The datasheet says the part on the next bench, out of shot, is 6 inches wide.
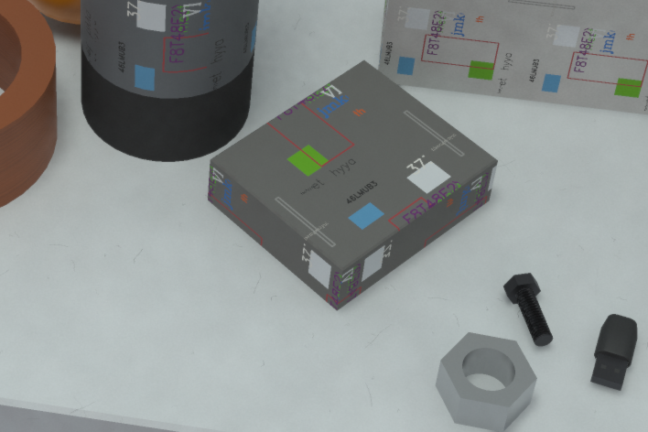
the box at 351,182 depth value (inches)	32
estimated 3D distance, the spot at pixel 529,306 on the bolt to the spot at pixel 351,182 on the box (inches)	3
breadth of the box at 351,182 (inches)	4
